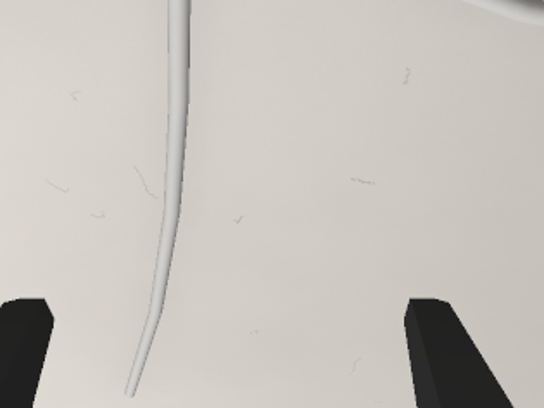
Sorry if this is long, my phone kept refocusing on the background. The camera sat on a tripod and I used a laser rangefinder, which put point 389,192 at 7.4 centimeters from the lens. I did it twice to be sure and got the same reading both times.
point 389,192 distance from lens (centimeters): 7.4
